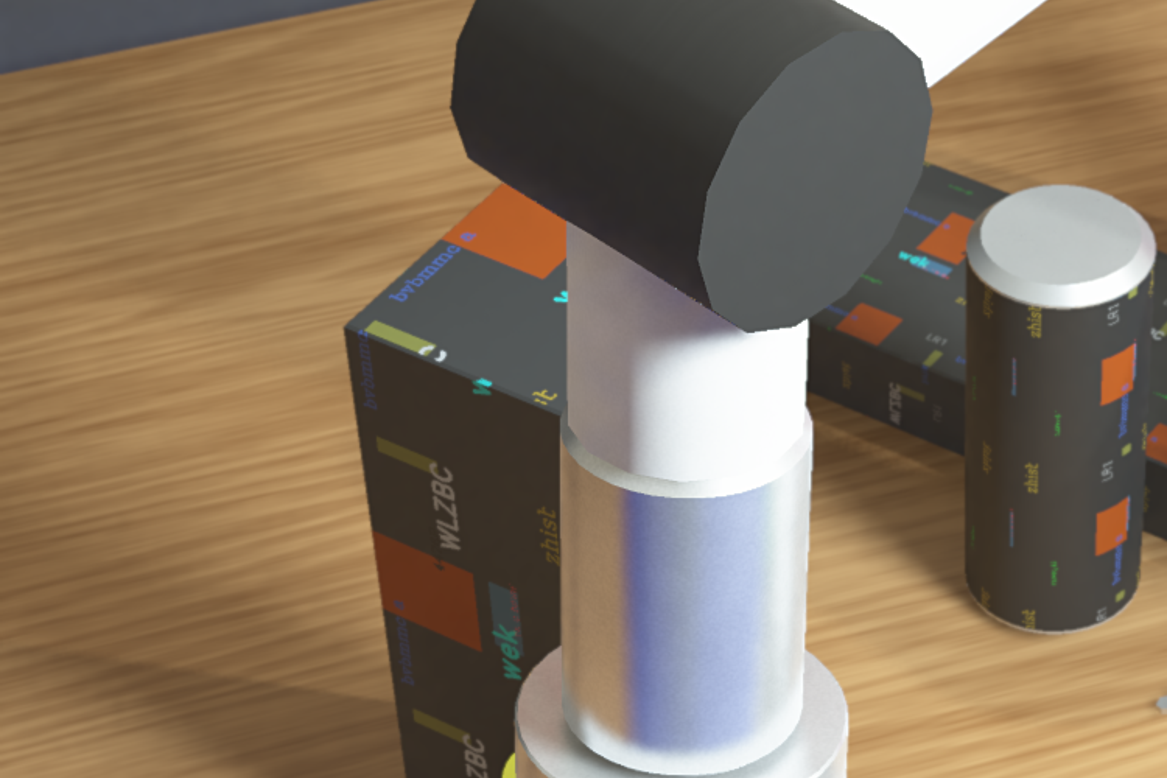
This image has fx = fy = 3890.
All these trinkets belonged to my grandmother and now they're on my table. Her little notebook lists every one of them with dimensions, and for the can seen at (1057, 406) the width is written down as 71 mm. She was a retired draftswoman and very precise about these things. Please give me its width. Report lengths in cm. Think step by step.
Physical size: about 7.1 cm (your figure)
So the width is 7.1 cm.
